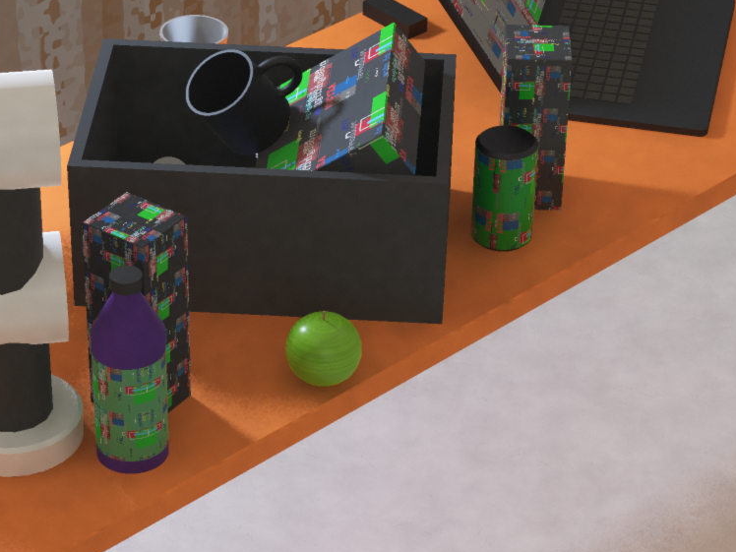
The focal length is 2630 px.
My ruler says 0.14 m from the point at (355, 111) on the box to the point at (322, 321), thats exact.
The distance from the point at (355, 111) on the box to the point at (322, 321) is 0.14 m.
